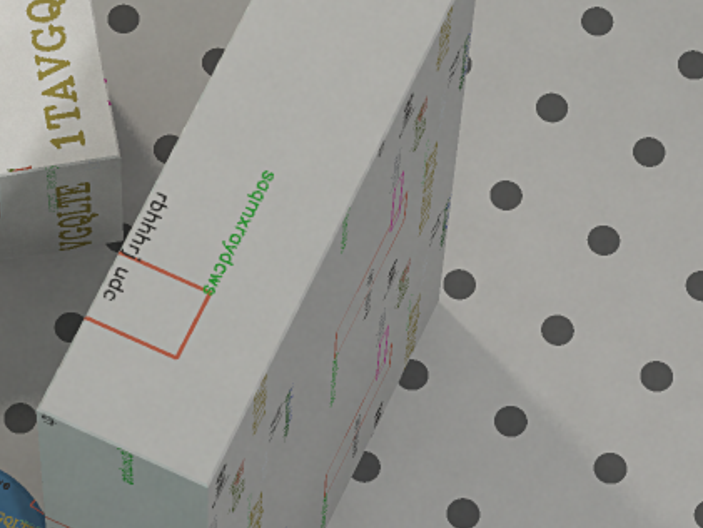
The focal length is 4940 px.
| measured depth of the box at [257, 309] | 1.41 m |
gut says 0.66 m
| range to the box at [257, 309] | 1.41 m |
